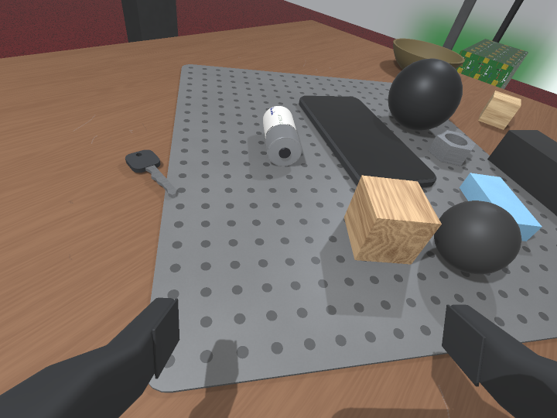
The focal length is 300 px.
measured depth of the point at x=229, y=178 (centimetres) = 22
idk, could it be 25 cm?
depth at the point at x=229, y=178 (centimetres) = 22
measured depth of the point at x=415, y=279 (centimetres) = 18
